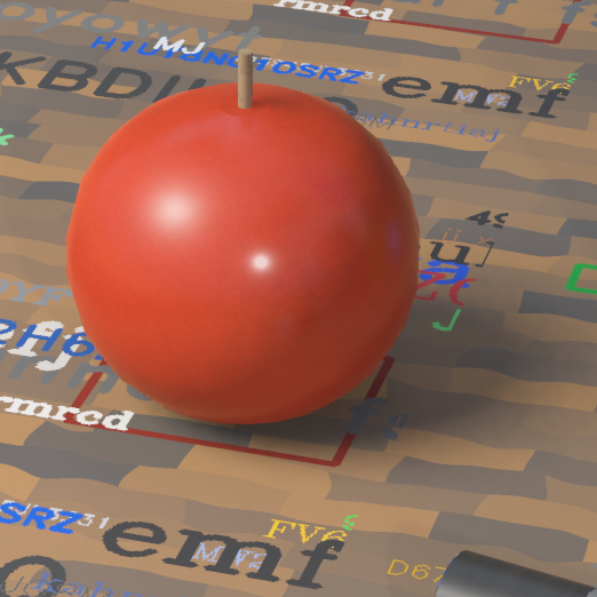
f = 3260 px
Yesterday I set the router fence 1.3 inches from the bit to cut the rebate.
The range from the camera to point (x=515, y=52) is 28.2 inches.
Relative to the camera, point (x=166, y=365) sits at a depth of 21.7 inches.
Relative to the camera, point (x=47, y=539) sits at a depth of 21.4 inches.
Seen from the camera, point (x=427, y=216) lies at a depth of 25.5 inches.
